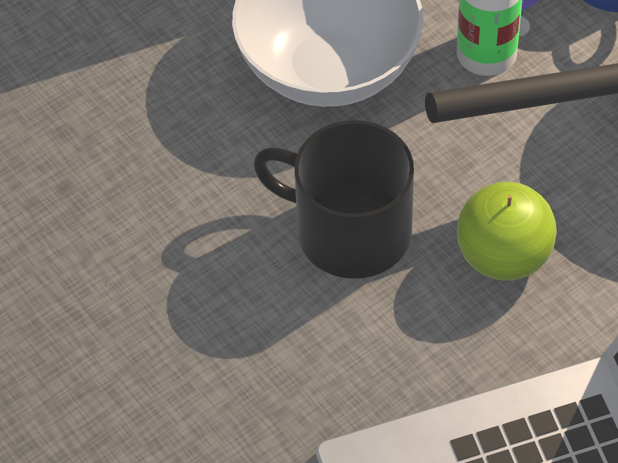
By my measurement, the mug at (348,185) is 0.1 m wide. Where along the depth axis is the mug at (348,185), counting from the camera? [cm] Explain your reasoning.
Real size ≈ 10.0 cm, as given
Edge pixels: (297, 219), (413, 177)
Size in the image = √((413 - 297)² + (219 - 177)²) = 123 px
Focal length ≈ 1990 px
Depth = focal length · real size / size in the image = 1990 · 10.0 / 123 = 161.8 cm
